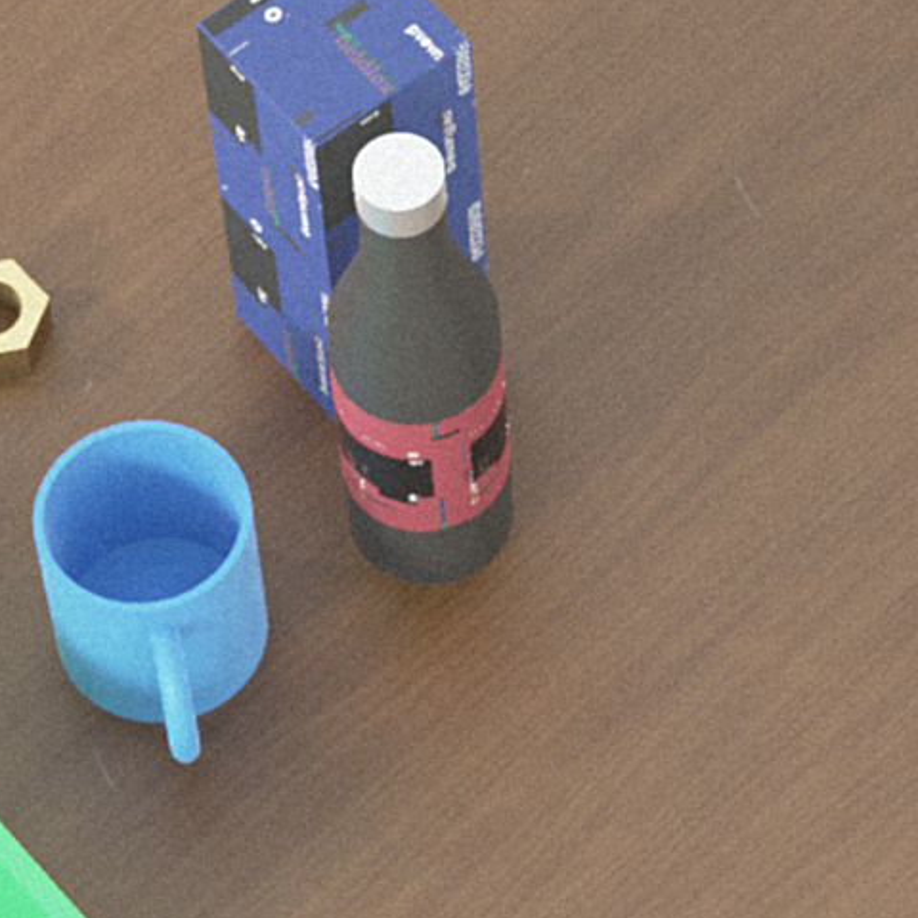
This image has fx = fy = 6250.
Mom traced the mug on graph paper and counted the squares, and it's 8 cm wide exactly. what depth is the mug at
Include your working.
Physical size = 8.0 cm (from the question)
Edge pixels: (51, 607), (261, 577)
Size in the image = √((261 - 51)² + (607 - 577)²) = 212 px
Depth = focal length · physical size / size in the image = 6250 · 8.0 / 212 = 235.8 cm
